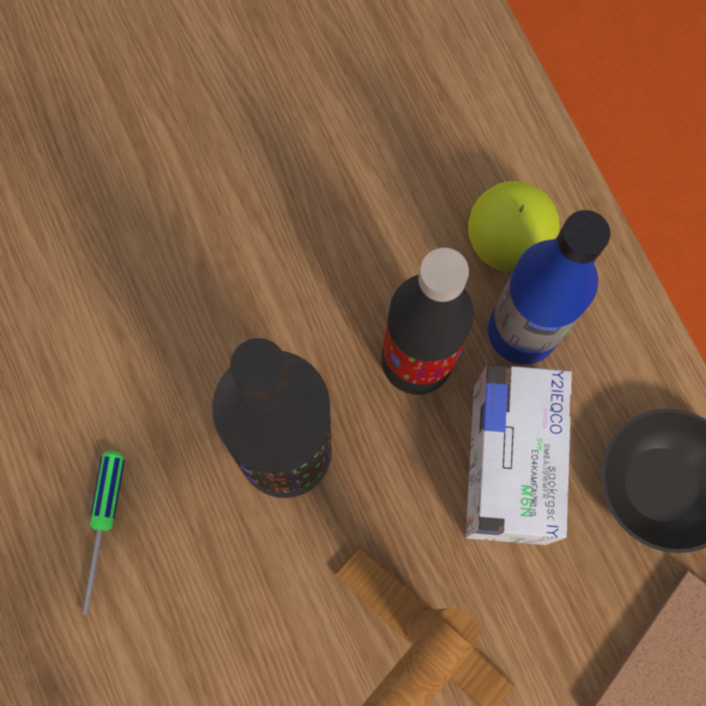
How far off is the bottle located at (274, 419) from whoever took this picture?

62.1cm

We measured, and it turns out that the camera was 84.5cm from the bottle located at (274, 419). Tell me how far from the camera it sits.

84.5cm

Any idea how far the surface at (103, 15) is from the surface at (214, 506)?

62.1cm

